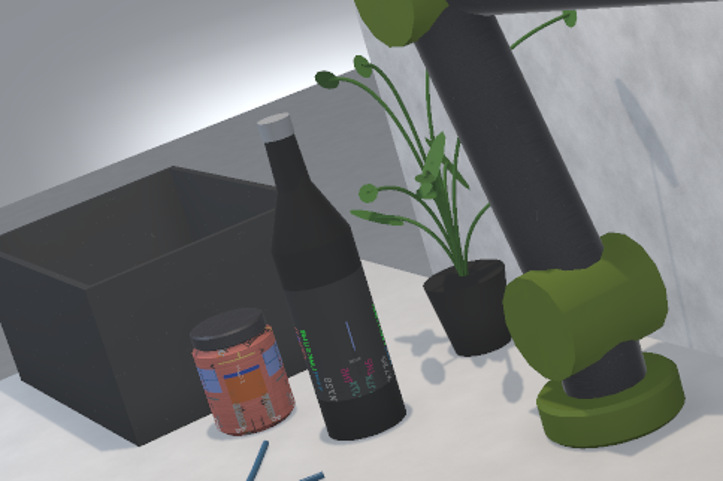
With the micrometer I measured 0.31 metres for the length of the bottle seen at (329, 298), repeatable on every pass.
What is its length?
0.31 metres

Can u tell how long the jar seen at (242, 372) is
0.12 metres

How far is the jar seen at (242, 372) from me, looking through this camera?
1.86 metres

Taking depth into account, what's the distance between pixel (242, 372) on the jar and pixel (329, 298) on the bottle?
0.16 metres

